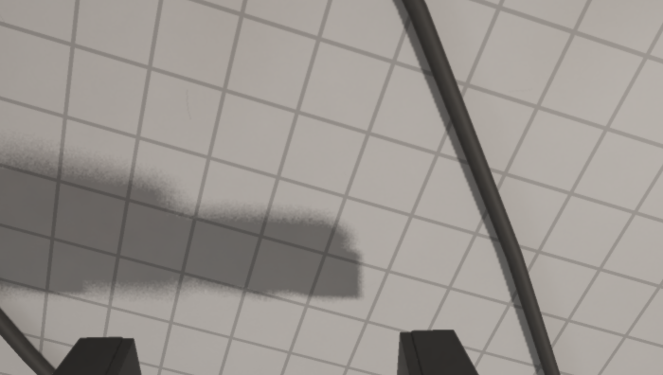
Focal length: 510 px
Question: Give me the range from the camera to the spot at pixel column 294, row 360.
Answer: 139 millimetres

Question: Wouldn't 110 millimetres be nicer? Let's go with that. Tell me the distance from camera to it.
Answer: 139 millimetres

